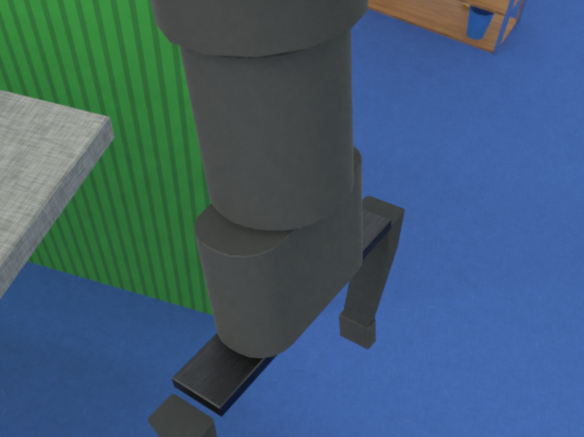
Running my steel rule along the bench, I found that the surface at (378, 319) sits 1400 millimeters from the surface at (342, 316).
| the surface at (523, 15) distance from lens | 2708 millimeters |
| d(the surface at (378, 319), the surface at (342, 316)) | 1400 millimeters |
